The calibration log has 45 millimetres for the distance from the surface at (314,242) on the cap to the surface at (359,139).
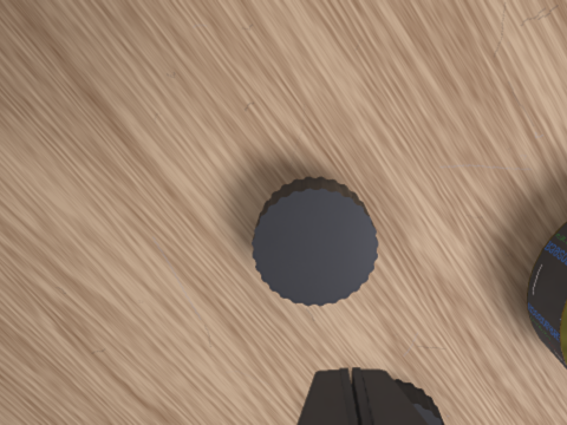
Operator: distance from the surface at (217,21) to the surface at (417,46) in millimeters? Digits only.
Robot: 75
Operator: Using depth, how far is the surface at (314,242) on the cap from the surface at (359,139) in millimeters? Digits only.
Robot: 45
